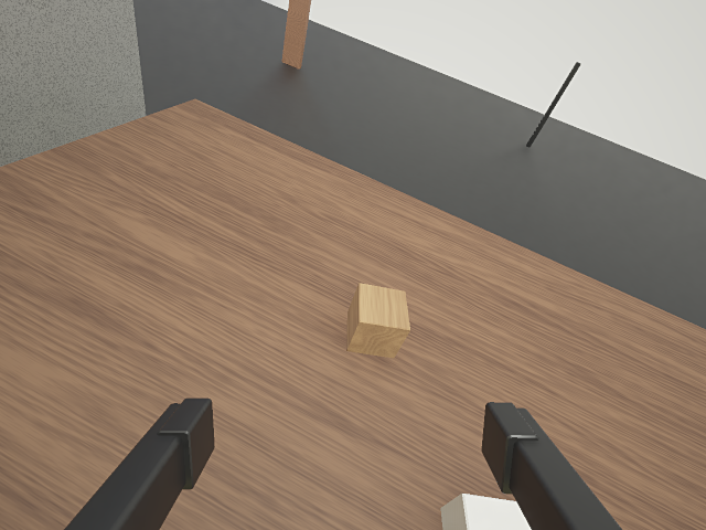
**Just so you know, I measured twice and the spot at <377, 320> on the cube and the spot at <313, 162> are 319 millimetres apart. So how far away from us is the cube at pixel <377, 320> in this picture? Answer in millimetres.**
About 308 millimetres.

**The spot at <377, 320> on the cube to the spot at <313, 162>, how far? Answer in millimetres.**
319 millimetres.

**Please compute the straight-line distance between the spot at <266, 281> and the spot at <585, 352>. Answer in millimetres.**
About 345 millimetres.

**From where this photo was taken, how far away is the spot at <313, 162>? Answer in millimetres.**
About 550 millimetres.

